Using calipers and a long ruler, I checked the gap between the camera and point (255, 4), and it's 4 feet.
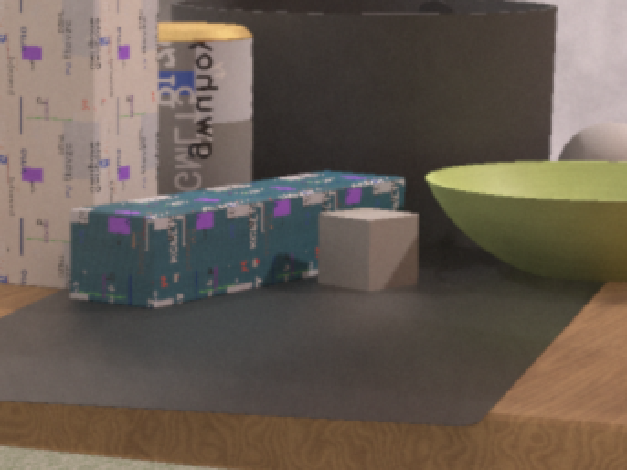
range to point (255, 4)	4 feet
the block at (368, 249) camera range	3 feet
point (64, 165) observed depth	3 feet
